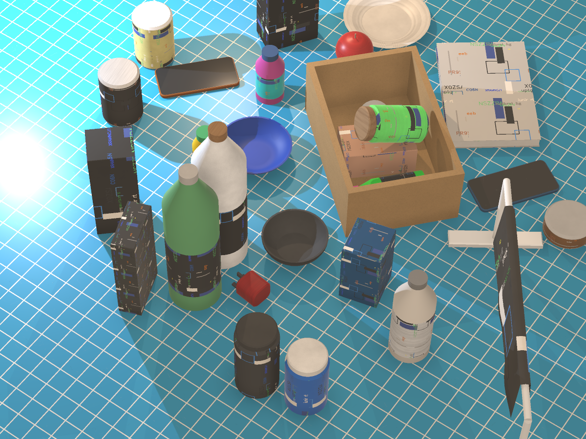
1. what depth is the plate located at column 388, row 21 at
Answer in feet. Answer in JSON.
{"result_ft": 9.8}
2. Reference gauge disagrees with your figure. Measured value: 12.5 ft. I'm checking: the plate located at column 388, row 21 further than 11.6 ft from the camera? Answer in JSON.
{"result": true}
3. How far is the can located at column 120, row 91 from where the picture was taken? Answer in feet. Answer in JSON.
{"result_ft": 11.5}
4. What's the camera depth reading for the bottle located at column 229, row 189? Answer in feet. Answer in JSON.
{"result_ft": 10.3}
